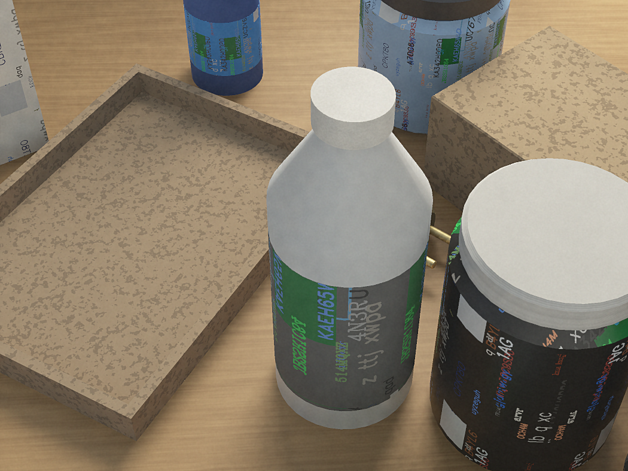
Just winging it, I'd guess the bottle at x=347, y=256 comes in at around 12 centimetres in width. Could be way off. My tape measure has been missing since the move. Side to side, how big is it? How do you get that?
Distance ≈ 40.5 cm
Endpoints: (268, 248), (427, 248)
Span in the image = 427 - 268 = 159 px
Focal length ≈ 1040 px
Actual span = distance × span in the image / focal length = 40.5 × 159 / 1040 = 6.2 cm
